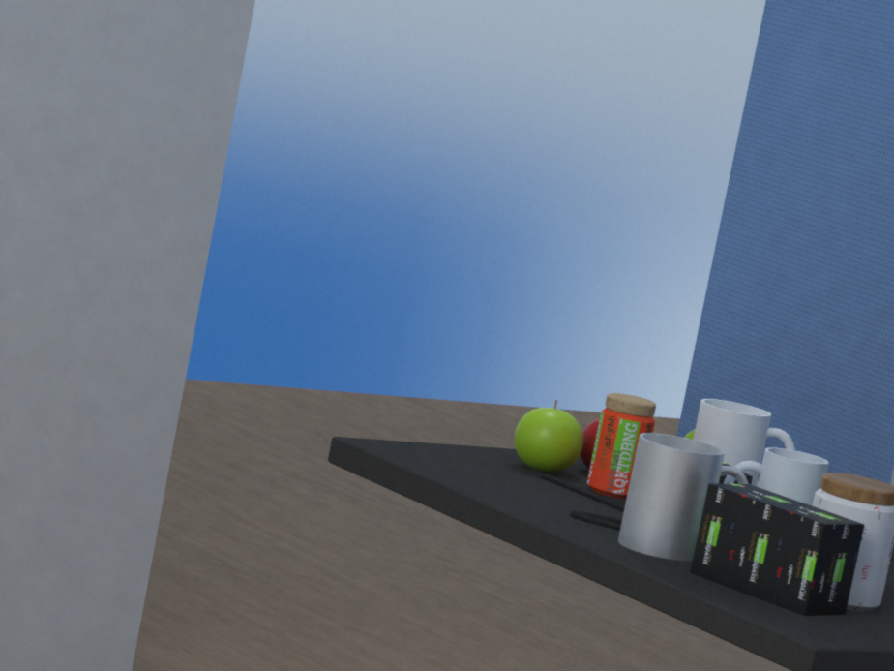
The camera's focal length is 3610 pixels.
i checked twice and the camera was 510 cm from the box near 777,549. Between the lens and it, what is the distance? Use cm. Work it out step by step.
Distance from the camera = 510.0 cm, as given
No estimate is needed, so the answer is 510.0 cm.
